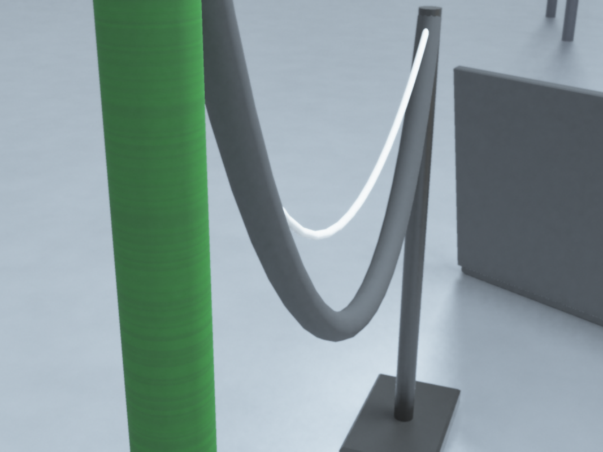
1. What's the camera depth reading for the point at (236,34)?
21.6 centimetres
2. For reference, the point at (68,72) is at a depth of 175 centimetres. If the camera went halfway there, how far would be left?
87.5 centimetres
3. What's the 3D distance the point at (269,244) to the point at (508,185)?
52.7 centimetres
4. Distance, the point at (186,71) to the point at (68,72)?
164.3 centimetres
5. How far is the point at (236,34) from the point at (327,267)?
65.6 centimetres
